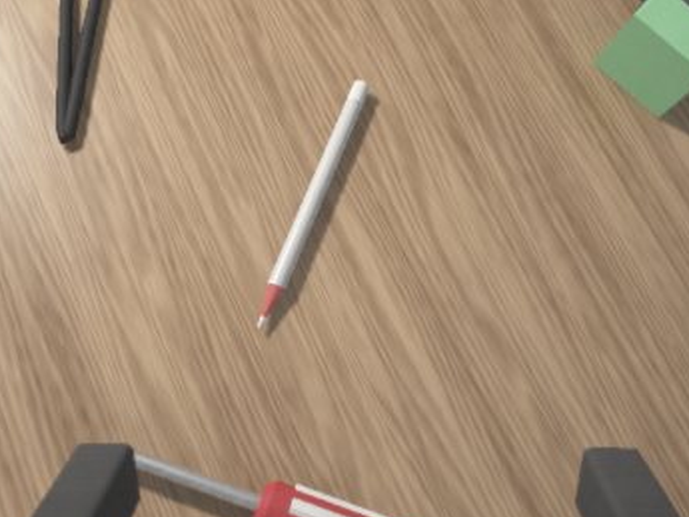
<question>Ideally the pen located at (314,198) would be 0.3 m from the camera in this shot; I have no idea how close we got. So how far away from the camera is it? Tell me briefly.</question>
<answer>Estimated at 0.258 m.</answer>
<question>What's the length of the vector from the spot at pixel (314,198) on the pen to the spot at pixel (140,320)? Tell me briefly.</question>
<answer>Estimated: 0.082 m.</answer>
